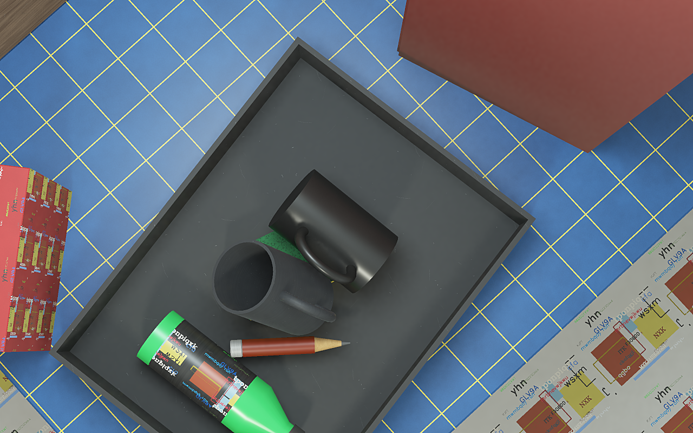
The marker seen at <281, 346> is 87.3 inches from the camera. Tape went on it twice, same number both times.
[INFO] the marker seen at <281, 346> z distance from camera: 87.3 inches
